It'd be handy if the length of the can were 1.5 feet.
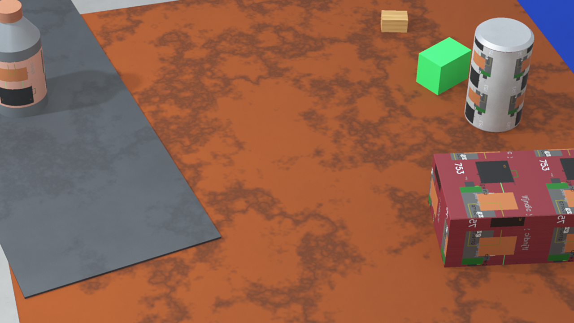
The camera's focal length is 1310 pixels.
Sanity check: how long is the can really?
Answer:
~0.4 feet
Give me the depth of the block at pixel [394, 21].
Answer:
~5.5 feet
